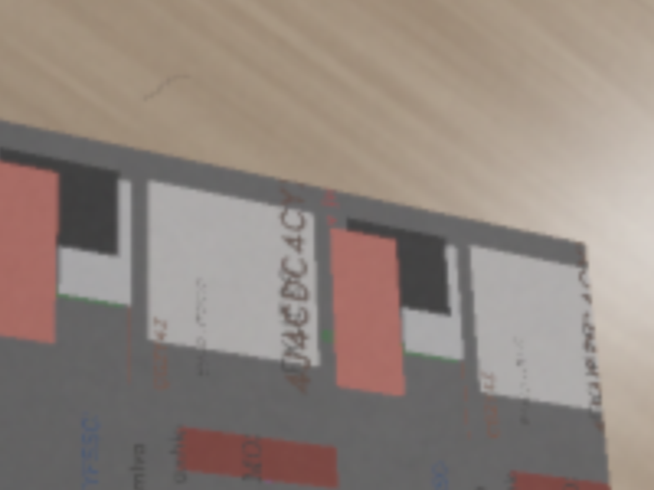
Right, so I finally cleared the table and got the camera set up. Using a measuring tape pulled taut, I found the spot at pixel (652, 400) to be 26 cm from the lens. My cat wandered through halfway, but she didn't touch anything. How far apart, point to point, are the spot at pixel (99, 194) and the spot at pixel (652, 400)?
10.7 cm
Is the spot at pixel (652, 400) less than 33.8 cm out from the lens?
Yep
